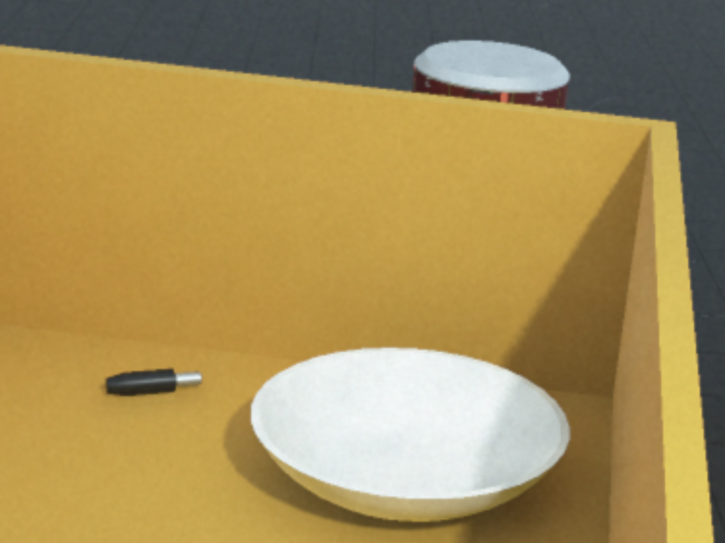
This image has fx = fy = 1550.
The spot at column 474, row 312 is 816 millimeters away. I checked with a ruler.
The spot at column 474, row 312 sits 816 millimeters from the camera.
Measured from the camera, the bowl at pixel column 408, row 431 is 763 millimeters away.
